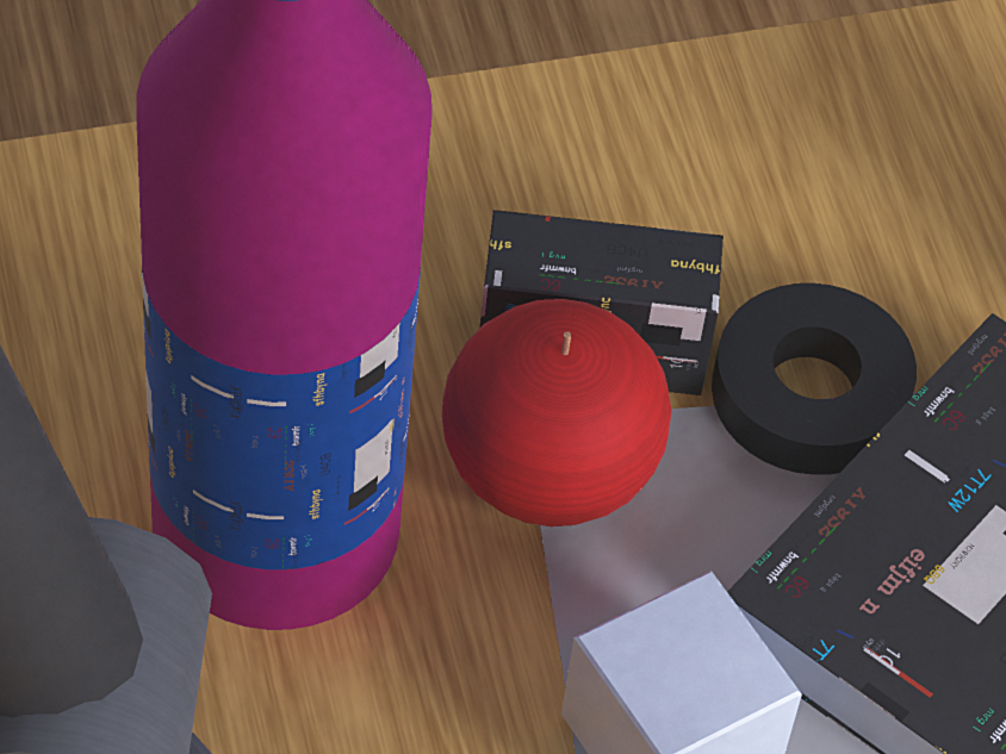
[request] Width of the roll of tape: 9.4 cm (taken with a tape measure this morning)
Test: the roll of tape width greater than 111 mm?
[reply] No.
